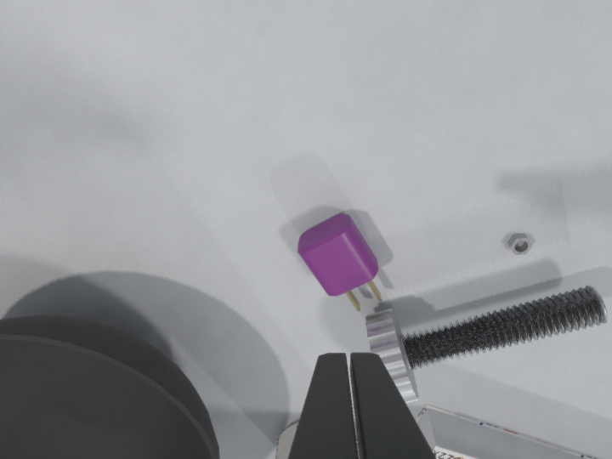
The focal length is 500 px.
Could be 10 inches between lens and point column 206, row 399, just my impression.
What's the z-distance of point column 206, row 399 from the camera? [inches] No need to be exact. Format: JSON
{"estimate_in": 12}
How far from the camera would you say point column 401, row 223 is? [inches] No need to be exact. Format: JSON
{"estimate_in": 10}
